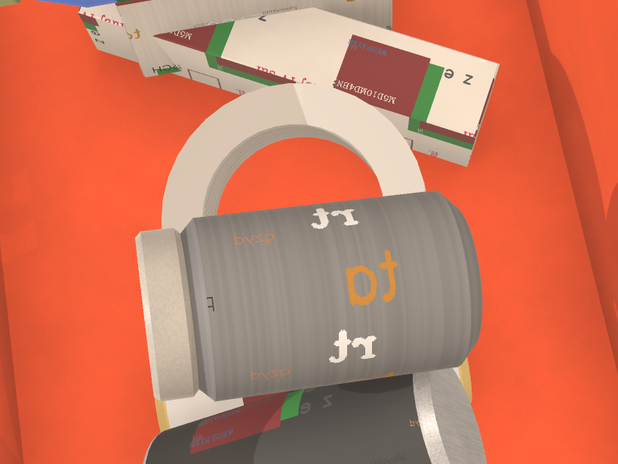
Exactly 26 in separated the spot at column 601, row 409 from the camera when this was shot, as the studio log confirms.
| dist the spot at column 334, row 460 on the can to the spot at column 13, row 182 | 12.2 in |
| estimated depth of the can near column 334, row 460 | 20.1 in |
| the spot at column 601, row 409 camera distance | 26 in |
